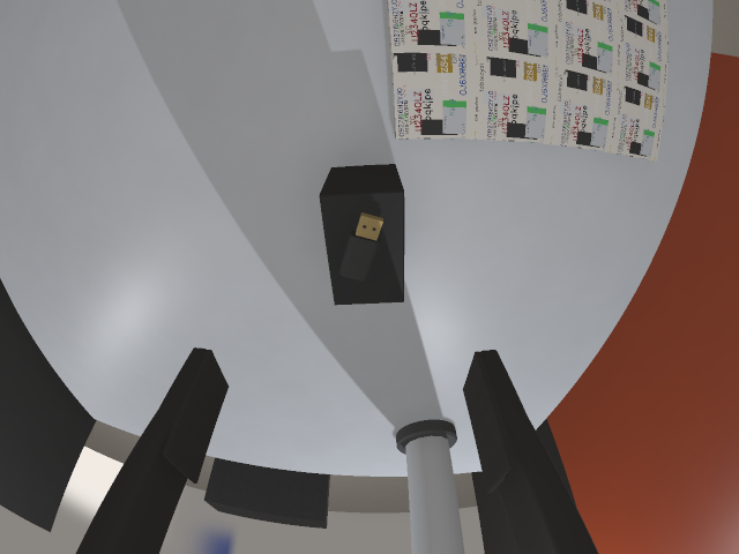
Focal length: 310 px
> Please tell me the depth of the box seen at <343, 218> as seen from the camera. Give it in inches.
The depth is 6.6 inches.
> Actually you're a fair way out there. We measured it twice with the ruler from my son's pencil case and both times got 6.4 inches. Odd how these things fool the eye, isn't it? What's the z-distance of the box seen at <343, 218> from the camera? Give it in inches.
6.4 inches, as you mentioned.
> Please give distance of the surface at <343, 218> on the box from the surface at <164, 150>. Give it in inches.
Straight line: 6.2 inches.
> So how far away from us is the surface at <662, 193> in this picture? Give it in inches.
7.9 inches from the camera.
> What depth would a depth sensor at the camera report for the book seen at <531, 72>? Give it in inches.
It's 6 inches away.
